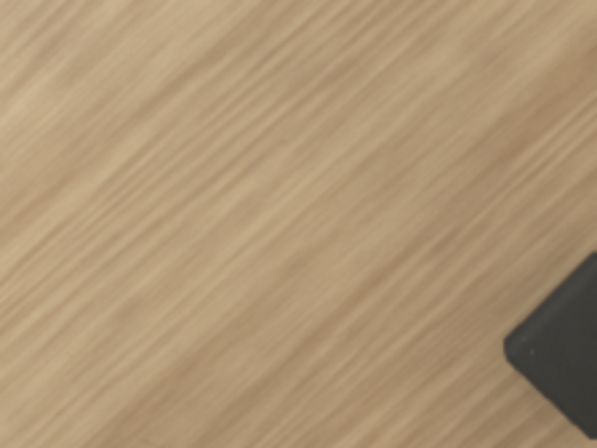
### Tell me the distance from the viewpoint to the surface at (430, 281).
approx. 0.372 m

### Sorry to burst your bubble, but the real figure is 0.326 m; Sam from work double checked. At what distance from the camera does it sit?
0.326 m

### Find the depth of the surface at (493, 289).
approx. 0.325 m

